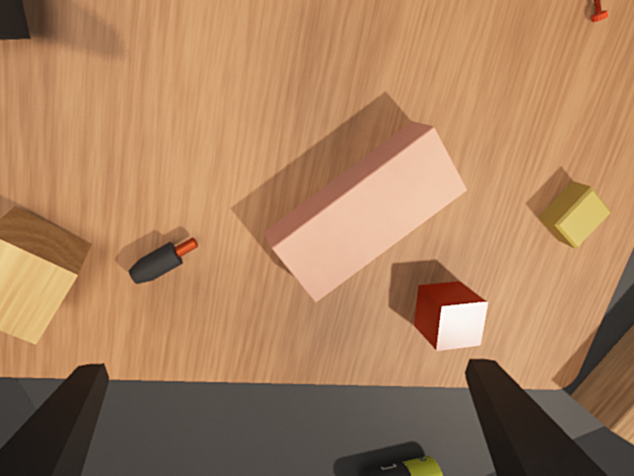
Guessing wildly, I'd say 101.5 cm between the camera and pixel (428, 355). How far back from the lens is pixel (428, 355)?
29.7 cm

